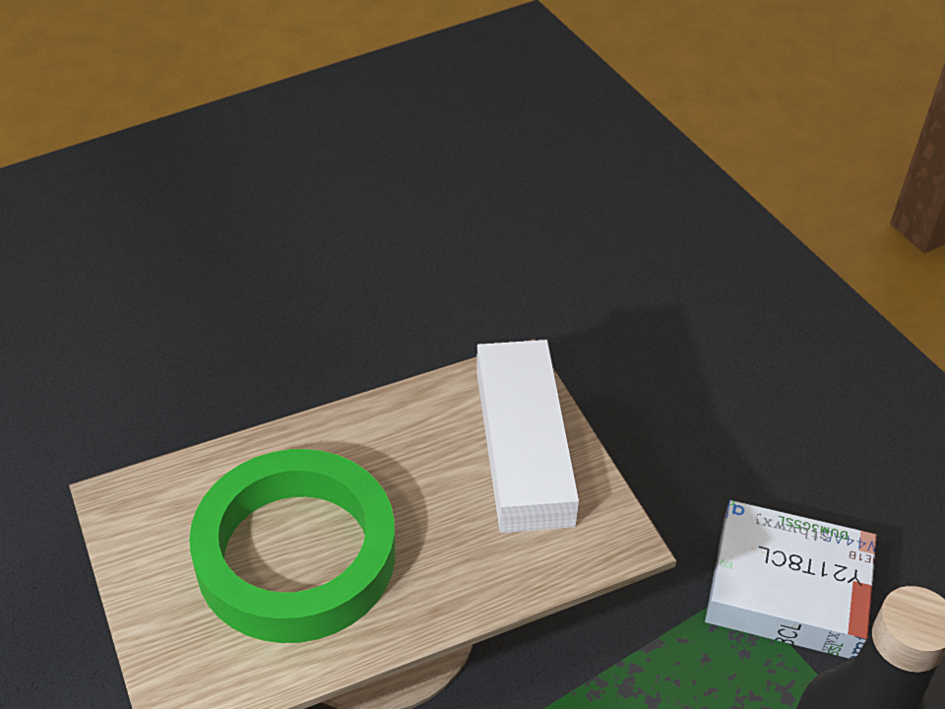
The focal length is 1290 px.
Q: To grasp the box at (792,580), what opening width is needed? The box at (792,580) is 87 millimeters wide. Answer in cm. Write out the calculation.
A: Physical span ≈ 8.7 cm (your figure)
There's nothing to calculate: the width is 8.7 cm.
